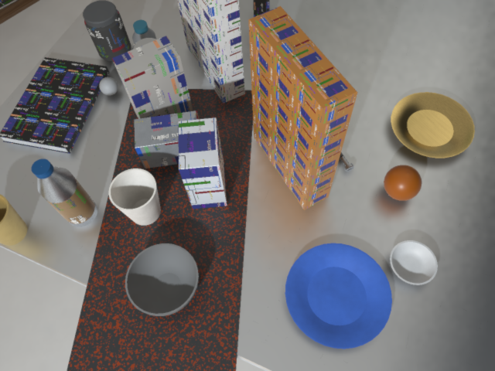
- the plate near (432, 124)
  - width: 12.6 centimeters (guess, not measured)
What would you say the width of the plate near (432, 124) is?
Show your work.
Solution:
Depth ≈ 88.4 cm
Edges: (391, 114), (474, 135)
Apparent span = √((474 - 391)² + (135 - 114)²) = 86 px
Focal length ≈ 430 px
True span = depth · apparent span / focal length = 88.4 · 86 / 430 = 17.7 cm
